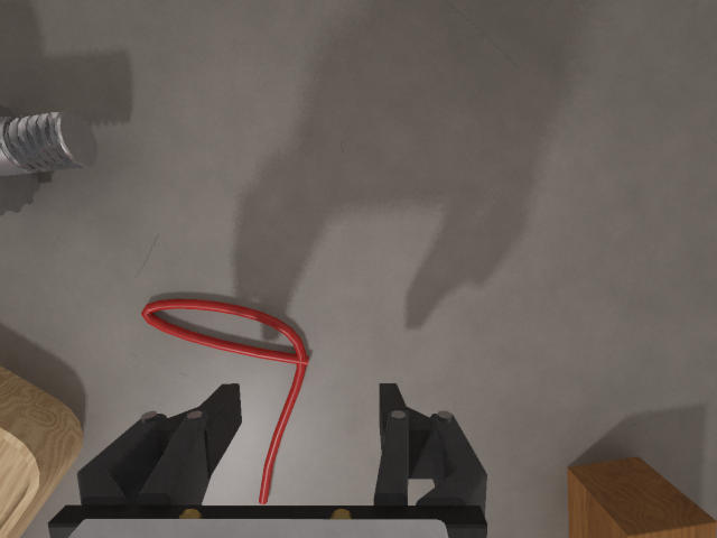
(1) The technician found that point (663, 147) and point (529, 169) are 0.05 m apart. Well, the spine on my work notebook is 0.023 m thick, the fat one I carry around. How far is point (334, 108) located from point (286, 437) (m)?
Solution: Approximately 0.124 m.
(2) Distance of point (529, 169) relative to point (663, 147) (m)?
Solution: 0.05 m.
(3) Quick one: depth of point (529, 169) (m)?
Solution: Approximately 0.126 m.
